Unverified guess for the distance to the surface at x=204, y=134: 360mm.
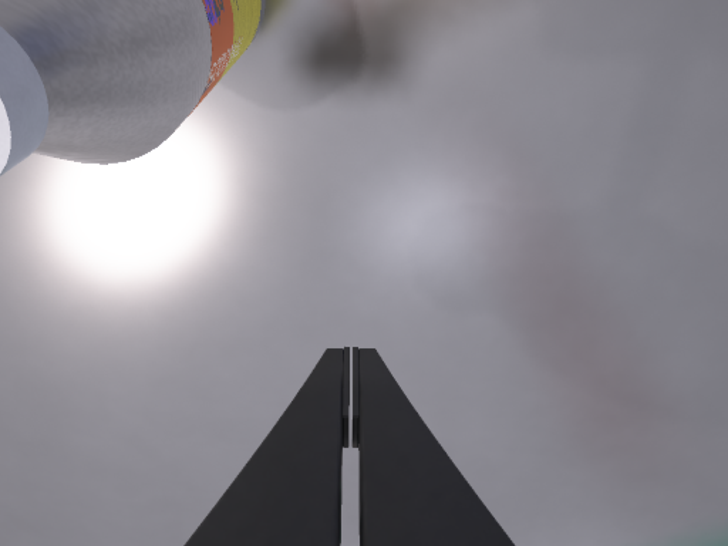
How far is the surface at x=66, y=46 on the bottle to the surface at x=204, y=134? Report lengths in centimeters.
17.4 centimetres
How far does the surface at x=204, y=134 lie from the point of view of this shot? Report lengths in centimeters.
27.3 centimetres
